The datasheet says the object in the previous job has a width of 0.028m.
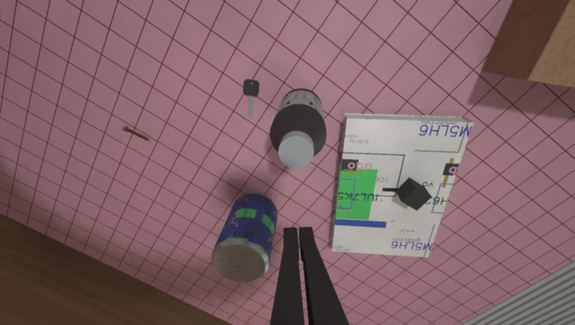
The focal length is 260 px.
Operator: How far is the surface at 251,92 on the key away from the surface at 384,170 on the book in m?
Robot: approx. 0.203m
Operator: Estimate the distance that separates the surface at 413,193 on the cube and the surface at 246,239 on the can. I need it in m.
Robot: approx. 0.216m
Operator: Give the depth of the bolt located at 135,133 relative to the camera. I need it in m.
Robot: approx. 0.374m
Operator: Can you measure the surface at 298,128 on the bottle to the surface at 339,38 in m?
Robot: approx. 0.146m
